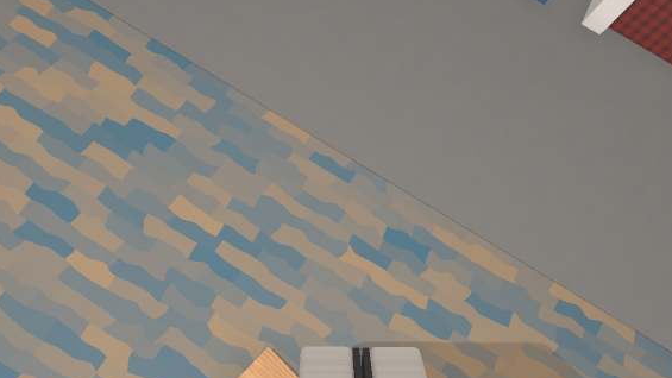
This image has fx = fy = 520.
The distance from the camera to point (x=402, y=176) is 1461 mm.
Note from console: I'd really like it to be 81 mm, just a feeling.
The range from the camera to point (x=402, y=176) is 1461 mm.
